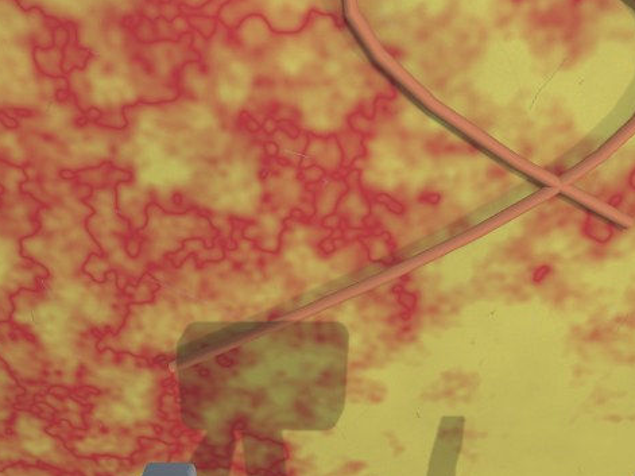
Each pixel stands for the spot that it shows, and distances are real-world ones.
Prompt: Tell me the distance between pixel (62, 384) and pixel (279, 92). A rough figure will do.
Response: roughly 15 cm

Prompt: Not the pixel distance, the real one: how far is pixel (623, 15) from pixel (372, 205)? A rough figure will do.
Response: roughly 9 cm

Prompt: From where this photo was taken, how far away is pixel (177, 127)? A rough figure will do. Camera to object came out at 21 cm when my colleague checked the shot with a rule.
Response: 21 cm

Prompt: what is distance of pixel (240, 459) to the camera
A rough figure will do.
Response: roughly 28 cm

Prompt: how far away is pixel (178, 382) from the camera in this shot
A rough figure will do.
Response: roughly 26 cm

